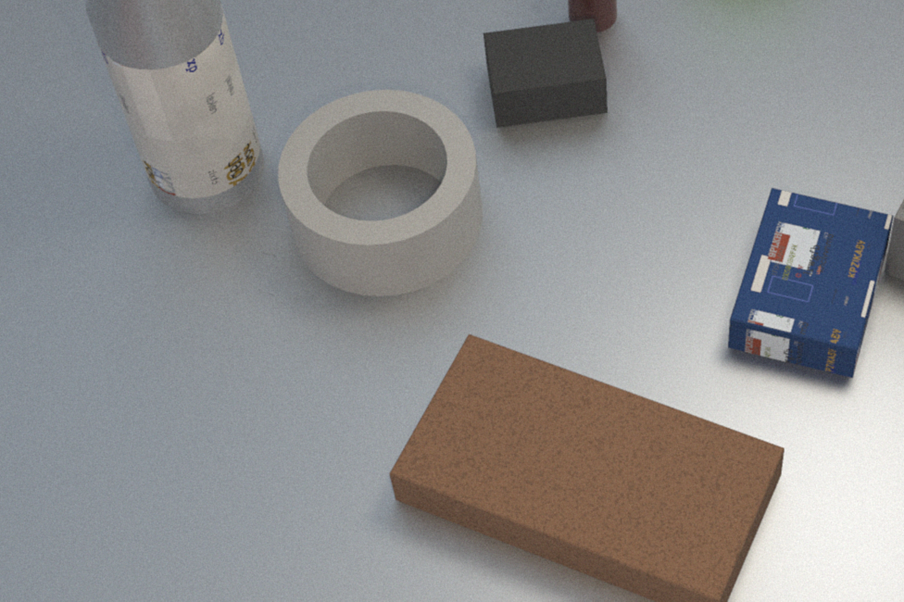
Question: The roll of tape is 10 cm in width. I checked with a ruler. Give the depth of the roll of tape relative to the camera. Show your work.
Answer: Actual span ≈ 10.0 cm (from the question)
Edge pixels: (286, 212), (477, 174)
Span in pixels = √((477 − 286)² + (212 − 174)²) = 195 px
Focal length ≈ 1790 px
Distance from the camera = focal length × actual span / span in pixels = 1790 × 10.0 / 195 = 91.8 cm
